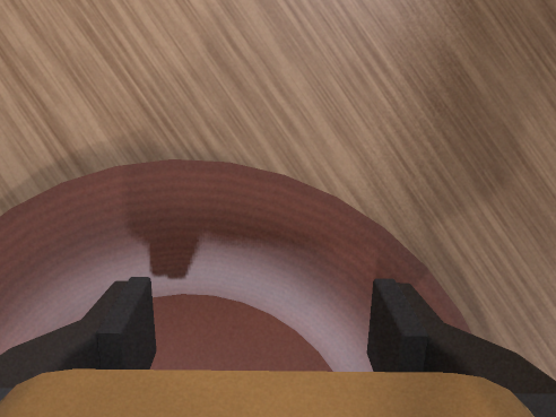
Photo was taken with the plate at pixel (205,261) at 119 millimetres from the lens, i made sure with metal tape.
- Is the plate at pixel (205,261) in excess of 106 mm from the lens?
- yep
